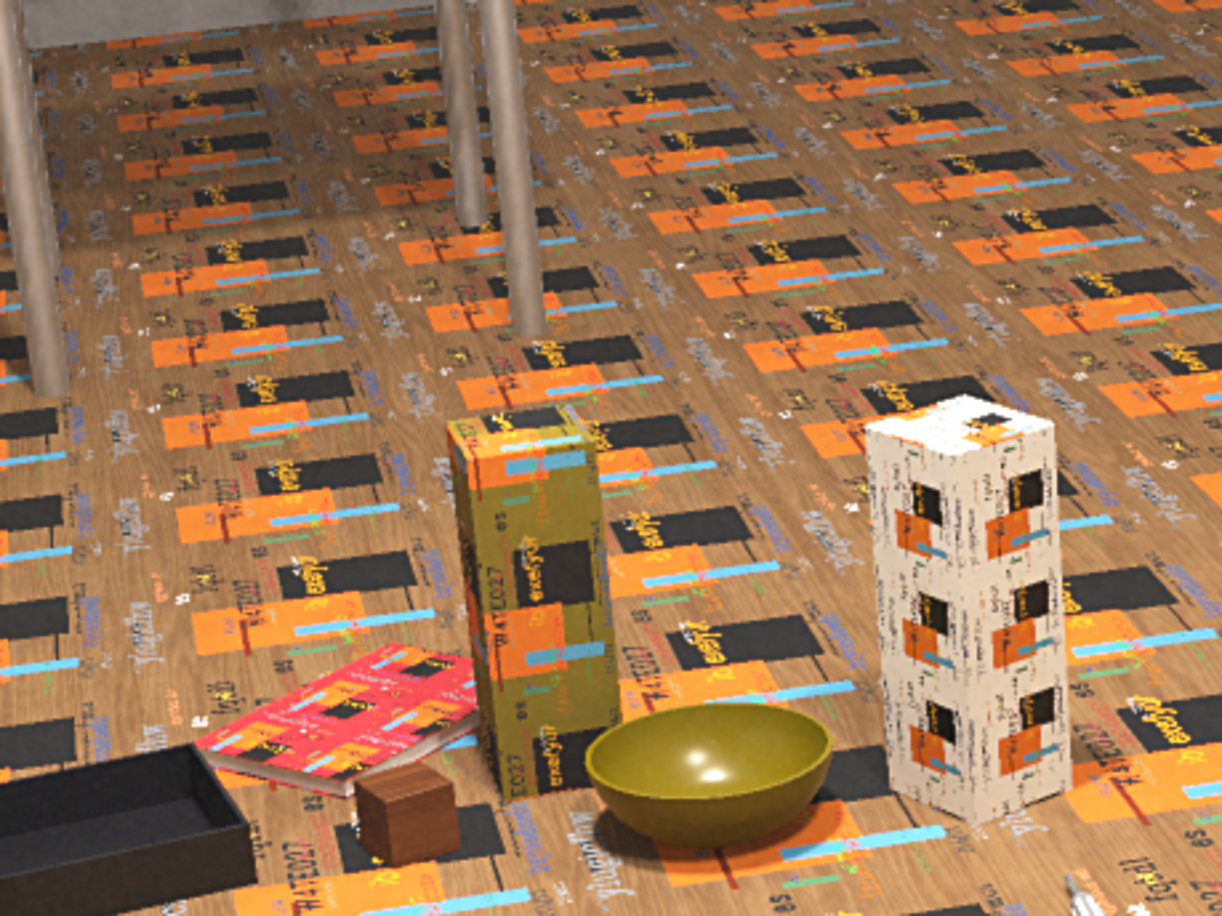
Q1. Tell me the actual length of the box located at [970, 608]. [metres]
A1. 0.23 m.

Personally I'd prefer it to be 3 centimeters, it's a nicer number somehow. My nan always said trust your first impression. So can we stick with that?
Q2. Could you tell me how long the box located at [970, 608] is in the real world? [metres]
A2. I make the box located at [970, 608] about 0.23 m.

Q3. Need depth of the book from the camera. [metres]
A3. 2.14 m or so.

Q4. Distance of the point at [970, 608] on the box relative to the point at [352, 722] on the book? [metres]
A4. Roughly 0.42 m in a straight line.

